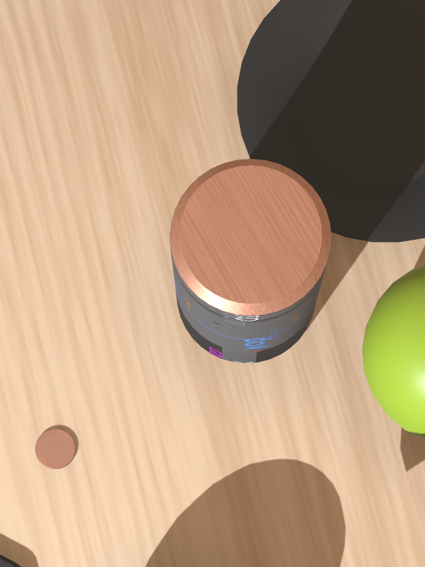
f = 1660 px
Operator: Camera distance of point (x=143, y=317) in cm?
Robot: 79.3 cm.
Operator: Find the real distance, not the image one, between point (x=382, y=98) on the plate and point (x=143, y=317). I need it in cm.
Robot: 15.8 cm.
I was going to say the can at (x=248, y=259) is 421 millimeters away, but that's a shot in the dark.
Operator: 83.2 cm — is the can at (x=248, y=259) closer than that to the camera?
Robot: Yes.
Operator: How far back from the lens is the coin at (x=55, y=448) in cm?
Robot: 77.7 cm.
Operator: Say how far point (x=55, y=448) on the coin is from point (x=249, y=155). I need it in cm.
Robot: 16.7 cm.
